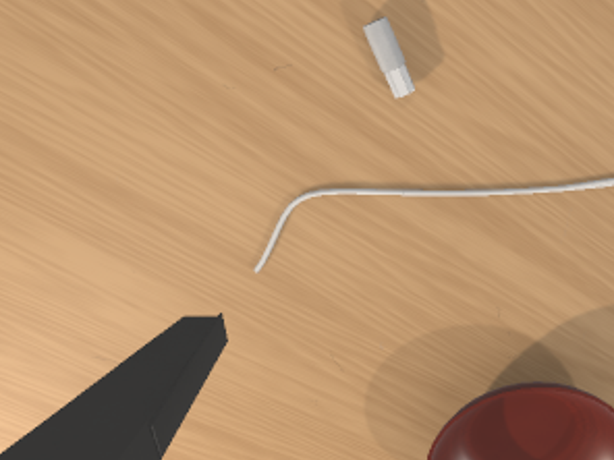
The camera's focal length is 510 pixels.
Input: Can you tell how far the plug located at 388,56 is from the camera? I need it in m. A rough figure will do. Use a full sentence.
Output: Seen from the camera, the plug located at 388,56 lies at a depth of 0.26 metres.
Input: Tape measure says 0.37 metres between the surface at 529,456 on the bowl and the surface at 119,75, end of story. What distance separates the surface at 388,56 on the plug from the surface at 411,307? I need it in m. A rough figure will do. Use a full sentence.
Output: The direct distance between the surface at 388,56 on the plug and the surface at 411,307 works out to 0.16 metres.
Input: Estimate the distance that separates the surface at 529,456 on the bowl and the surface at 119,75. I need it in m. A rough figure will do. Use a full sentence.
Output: Taking depth into account, the surface at 529,456 on the bowl and the surface at 119,75 are 0.37 metres apart.
